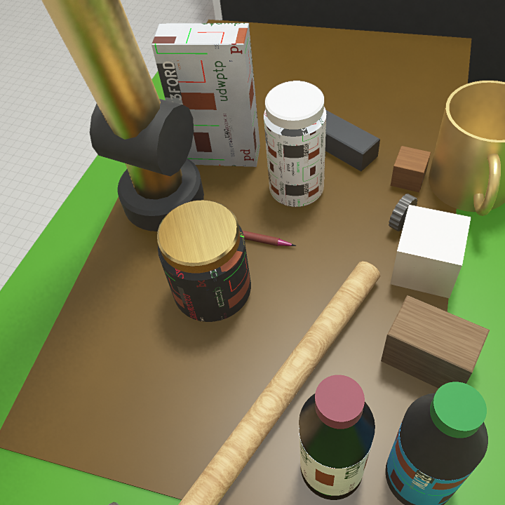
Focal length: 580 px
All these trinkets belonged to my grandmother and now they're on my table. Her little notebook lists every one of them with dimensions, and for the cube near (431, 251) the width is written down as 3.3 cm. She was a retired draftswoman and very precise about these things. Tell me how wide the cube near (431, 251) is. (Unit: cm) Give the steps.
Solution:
Real size ≈ 3.3 cm (your figure)
So the width is 3.3 cm.
